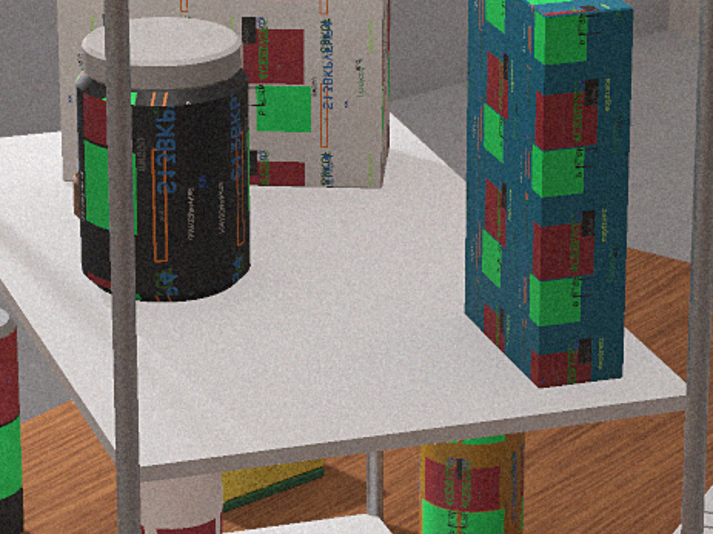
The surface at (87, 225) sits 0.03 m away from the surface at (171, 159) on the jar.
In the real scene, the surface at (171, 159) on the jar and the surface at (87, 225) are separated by 0.03 m, point to point.
